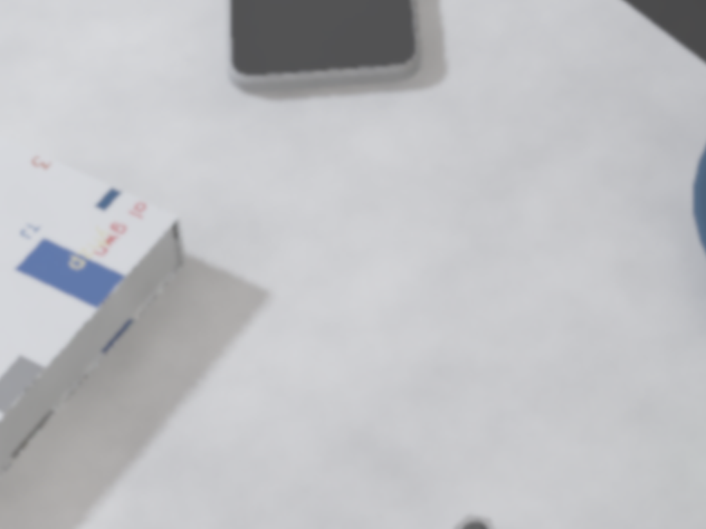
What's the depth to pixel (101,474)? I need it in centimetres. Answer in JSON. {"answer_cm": 92.9}
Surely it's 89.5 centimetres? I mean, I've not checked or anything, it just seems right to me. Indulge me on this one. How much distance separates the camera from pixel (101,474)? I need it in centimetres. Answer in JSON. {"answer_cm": 92.9}
